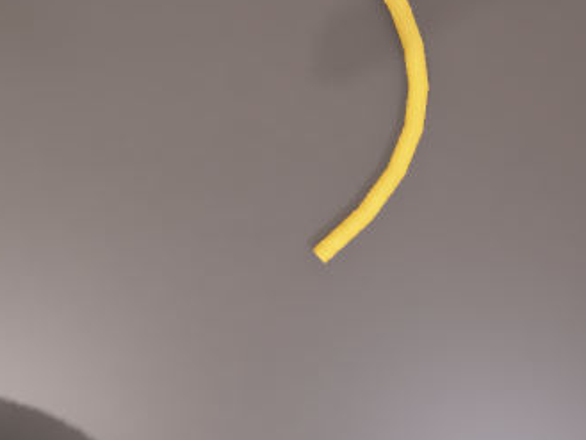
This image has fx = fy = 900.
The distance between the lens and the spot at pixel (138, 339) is 8 inches.
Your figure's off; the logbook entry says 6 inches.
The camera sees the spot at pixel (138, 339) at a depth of 6 inches.
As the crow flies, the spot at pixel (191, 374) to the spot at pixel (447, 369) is 2 inches.
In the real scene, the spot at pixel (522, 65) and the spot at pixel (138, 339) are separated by 3 inches, point to point.
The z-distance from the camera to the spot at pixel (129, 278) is 6 inches.
